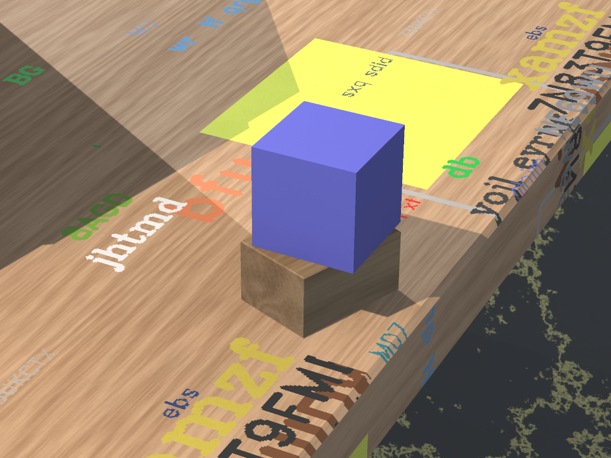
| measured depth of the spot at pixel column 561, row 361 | 39 in. |
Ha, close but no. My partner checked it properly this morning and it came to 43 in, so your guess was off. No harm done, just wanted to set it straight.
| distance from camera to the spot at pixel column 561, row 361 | 43 in. |
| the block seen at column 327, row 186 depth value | 19.5 in. |
